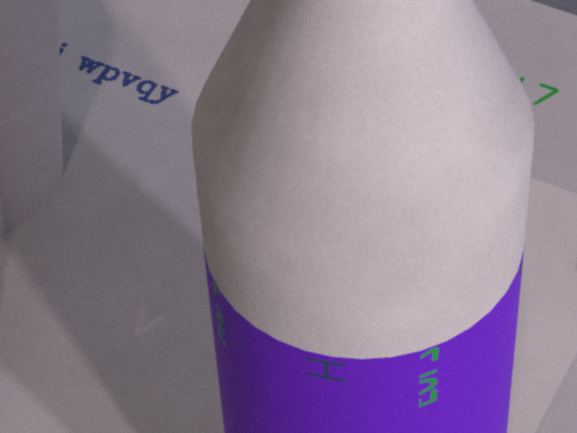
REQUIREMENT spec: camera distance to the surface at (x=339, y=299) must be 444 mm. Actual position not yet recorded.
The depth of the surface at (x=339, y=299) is 405 mm.
